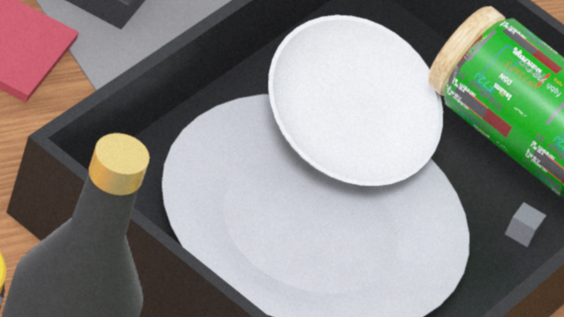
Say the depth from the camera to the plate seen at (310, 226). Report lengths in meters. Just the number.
2.04
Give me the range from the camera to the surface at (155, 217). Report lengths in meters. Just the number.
2.01
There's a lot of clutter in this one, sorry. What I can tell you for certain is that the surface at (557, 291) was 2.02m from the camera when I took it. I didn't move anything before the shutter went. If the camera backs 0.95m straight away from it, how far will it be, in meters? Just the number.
2.97
